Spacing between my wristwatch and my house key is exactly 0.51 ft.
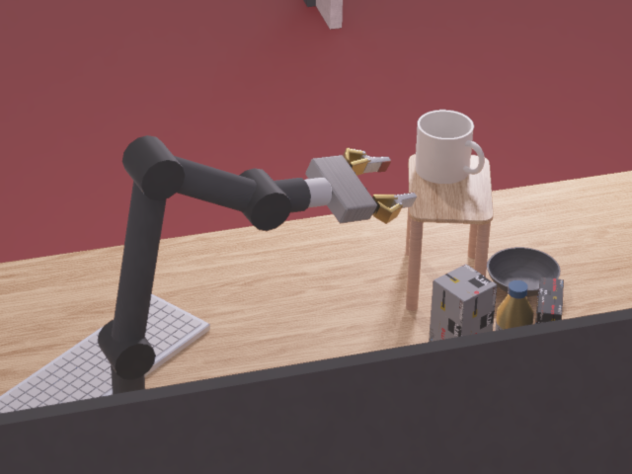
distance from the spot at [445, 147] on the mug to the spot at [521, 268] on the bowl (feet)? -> 1
